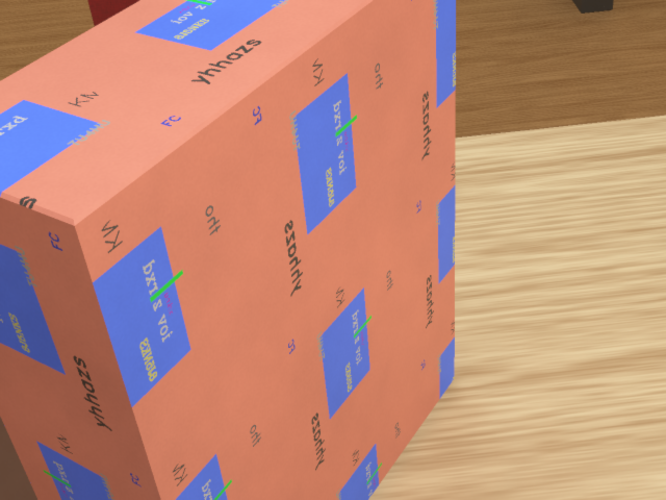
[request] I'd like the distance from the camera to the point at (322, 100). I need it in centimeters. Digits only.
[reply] 24.1
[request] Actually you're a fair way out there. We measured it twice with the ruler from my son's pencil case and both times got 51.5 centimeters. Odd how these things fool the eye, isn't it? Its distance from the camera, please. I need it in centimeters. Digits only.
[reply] 51.5
